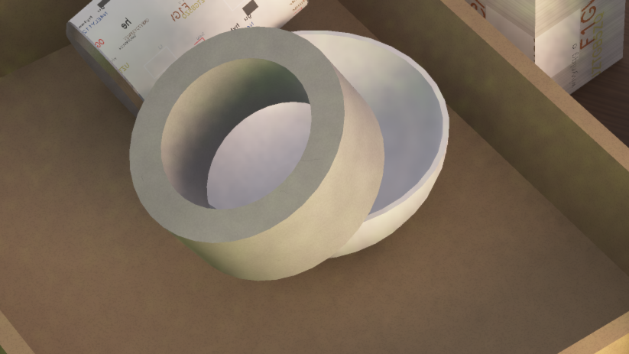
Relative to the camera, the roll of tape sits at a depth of 107 centimeters.
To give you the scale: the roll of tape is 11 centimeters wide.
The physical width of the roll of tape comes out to 11 centimeters.
